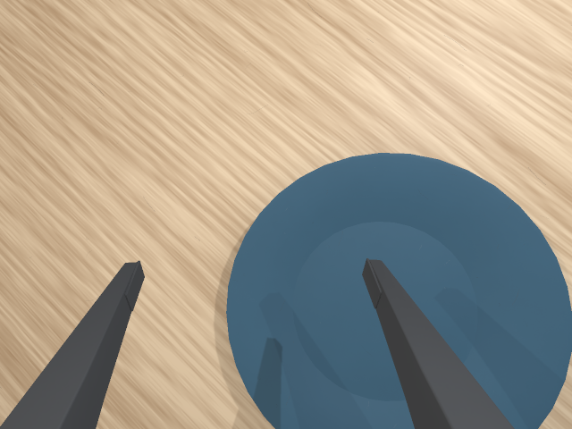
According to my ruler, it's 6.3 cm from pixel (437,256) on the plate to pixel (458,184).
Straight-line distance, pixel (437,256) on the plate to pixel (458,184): 6.3 cm.
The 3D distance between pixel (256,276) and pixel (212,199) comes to 8.7 cm.
